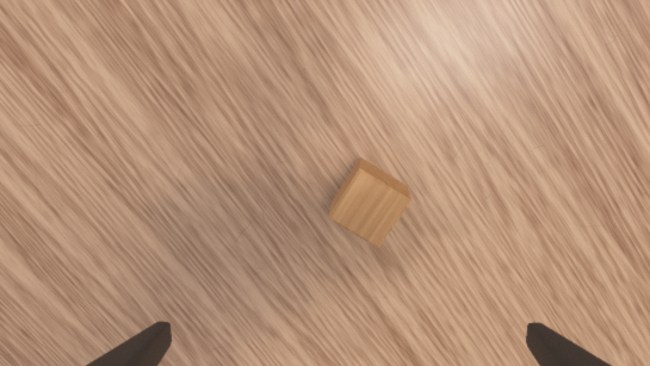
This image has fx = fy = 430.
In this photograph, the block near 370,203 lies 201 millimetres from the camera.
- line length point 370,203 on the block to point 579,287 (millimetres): 130
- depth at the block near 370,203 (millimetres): 201
